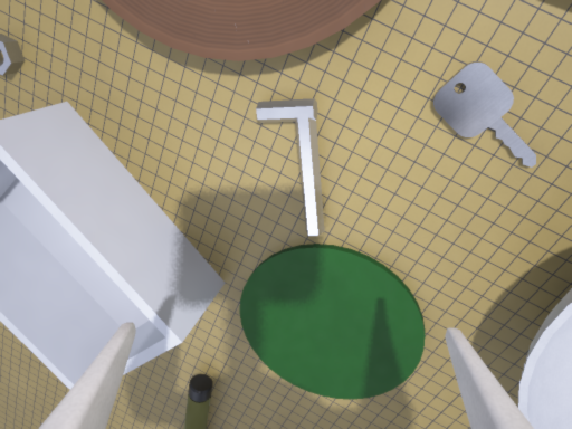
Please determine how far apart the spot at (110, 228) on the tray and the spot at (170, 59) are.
about 0.08 meters
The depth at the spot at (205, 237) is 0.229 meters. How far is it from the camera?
0.229 meters
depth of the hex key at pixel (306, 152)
about 0.184 meters
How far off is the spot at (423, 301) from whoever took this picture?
about 0.208 meters
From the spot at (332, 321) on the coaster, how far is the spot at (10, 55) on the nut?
about 0.203 meters
